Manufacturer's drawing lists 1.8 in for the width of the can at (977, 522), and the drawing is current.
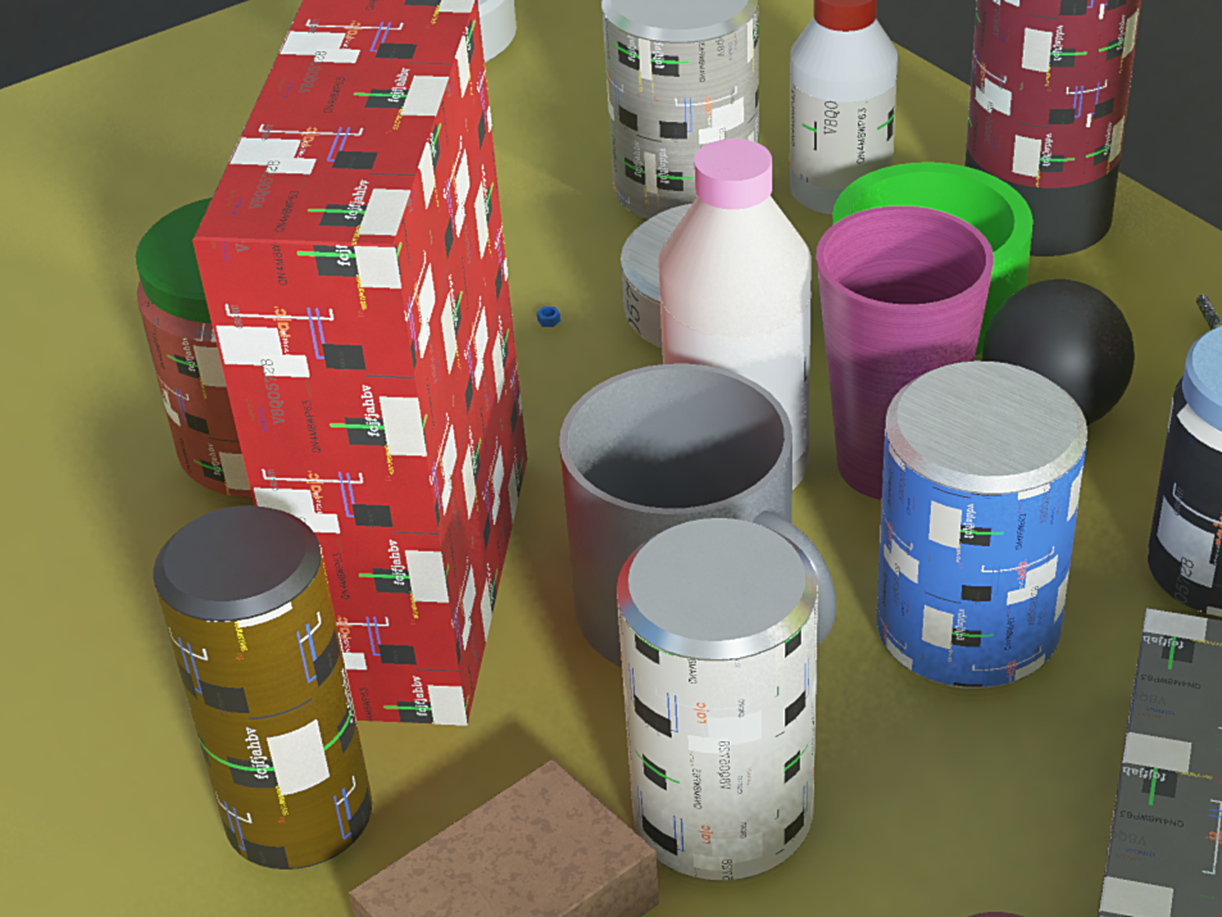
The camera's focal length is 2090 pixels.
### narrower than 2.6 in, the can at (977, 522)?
Yes.

